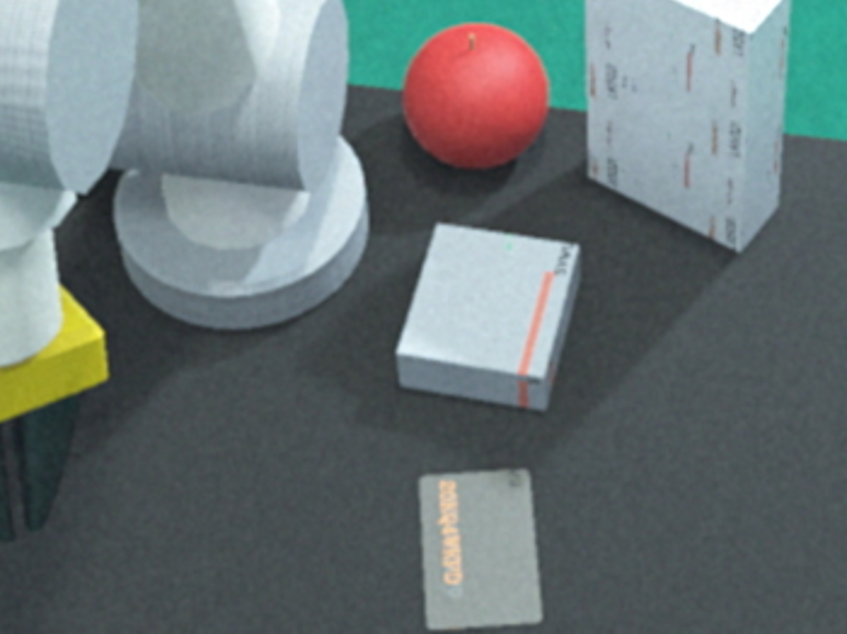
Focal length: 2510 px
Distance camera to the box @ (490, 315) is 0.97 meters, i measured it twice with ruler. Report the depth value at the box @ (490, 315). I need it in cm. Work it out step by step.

Depth ≈ 97.0 cm (from the question)
So the depth is 97.0 cm.
